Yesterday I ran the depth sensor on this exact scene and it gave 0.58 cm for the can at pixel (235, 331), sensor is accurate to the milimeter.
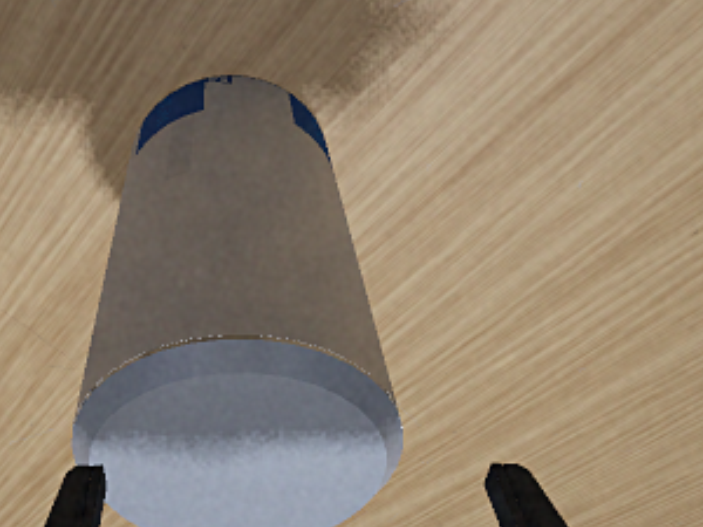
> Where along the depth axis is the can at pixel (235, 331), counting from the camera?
That 0.58 cm doesn't fit this picture. I'd estimate 10.8 cm.
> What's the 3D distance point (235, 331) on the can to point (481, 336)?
Somewhere around 19.5 cm.
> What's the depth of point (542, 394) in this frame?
Looks like 31.8 cm.
